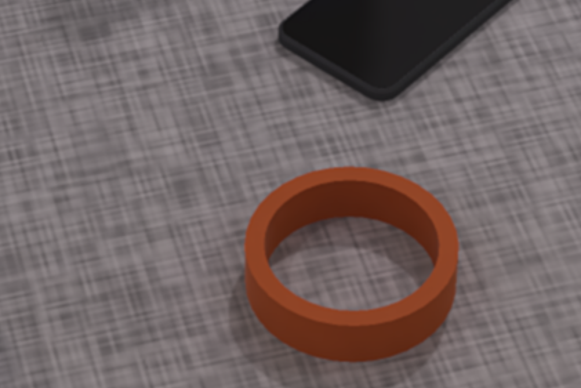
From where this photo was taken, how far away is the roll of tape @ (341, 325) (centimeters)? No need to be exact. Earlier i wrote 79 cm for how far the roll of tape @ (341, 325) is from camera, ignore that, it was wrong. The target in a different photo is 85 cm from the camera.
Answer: 111 cm.
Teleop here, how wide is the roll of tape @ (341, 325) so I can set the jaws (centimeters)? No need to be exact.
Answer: 9 cm.
